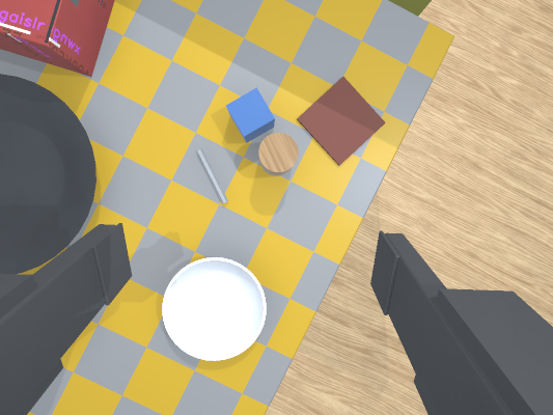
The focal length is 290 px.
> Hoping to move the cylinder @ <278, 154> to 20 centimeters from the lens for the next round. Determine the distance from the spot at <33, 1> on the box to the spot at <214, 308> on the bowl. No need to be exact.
~33 centimeters
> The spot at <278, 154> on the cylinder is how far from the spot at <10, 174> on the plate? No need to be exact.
~29 centimeters
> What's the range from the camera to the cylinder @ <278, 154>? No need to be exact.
~27 centimeters
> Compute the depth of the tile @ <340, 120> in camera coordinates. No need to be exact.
~32 centimeters
